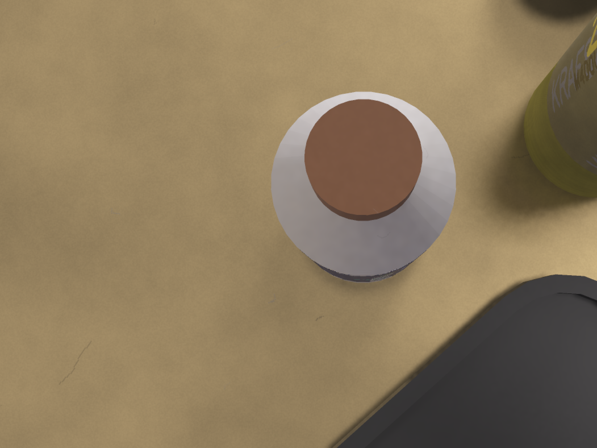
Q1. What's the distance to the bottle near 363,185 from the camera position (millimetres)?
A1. Somewhere near 184 millimetres.

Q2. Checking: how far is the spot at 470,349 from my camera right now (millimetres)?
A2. It's 288 millimetres away.

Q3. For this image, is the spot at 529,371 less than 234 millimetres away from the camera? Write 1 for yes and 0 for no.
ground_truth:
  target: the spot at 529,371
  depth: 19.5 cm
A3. 1

